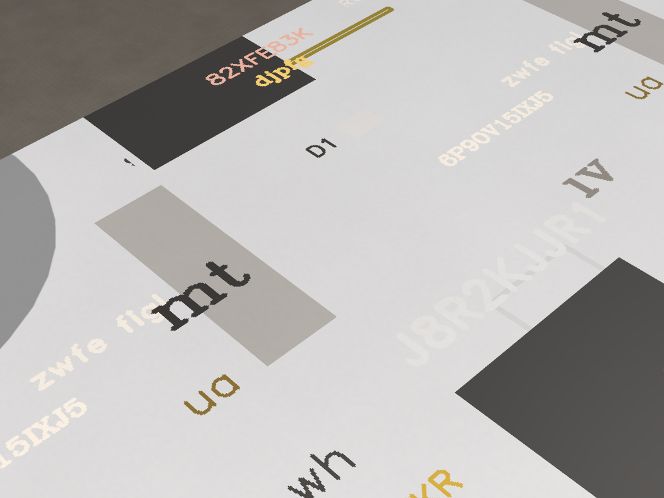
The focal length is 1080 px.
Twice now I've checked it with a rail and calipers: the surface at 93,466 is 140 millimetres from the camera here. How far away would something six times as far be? 840 millimetres
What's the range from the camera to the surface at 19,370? 152 millimetres
